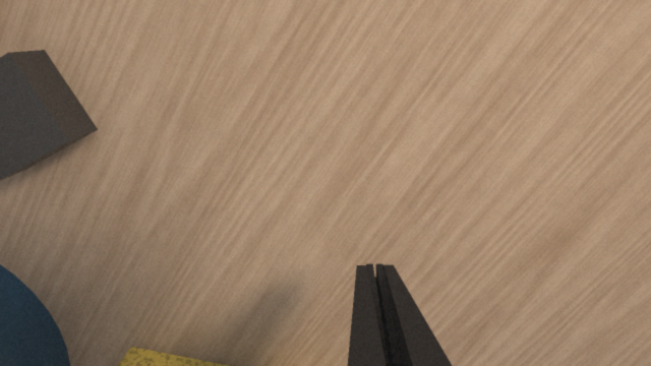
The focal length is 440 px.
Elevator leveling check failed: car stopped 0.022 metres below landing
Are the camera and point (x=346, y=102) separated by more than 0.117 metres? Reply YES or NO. YES.
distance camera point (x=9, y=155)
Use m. 0.138 metres.
